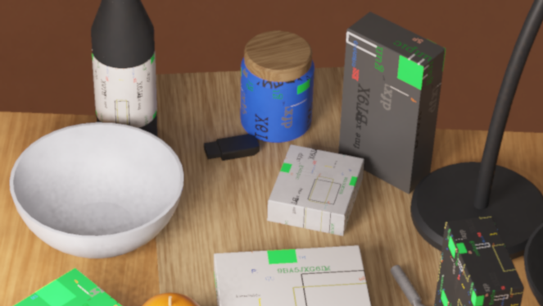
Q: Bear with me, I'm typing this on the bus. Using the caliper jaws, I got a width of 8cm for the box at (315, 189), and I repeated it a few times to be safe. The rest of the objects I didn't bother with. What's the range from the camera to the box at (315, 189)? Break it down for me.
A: Real size ≈ 8.0 cm (as stated)
Opposite edges: (276, 182), (355, 197)
Size in pixels = √((355 - 276)² + (197 - 182)²) = 80 px
Focal length ≈ 1620 px
Depth = focal length · real size / size in pixels = 1620 · 8.0 / 80 = 162.0 cm
